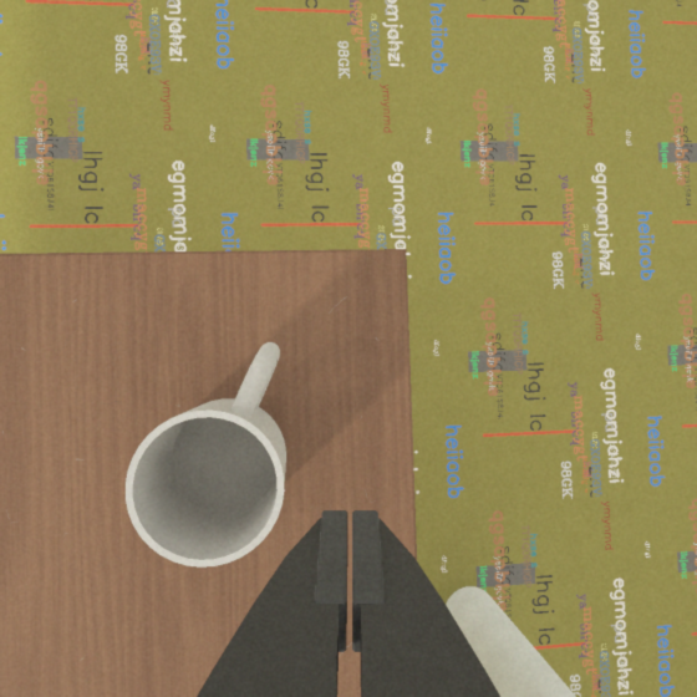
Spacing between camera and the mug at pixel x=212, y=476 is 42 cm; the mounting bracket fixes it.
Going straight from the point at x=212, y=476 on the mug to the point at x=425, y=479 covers 90 cm.
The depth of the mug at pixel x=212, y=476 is 42 cm.
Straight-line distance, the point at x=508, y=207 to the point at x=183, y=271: 103 cm.
